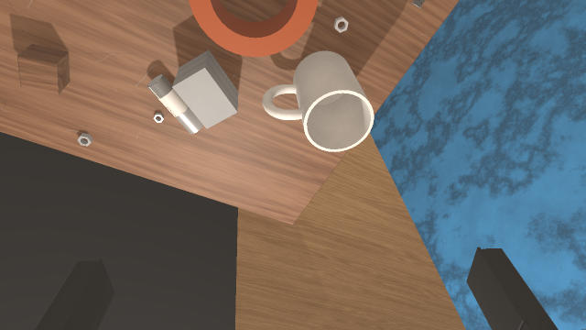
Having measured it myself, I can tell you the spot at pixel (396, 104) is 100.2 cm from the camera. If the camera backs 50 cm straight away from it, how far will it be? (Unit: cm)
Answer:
150.2 cm
